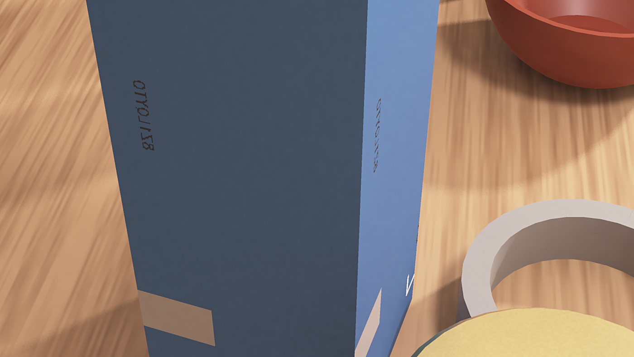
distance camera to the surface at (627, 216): 0.4m
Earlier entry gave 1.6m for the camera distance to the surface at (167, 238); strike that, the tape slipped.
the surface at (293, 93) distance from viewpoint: 0.25m
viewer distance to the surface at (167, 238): 0.3m
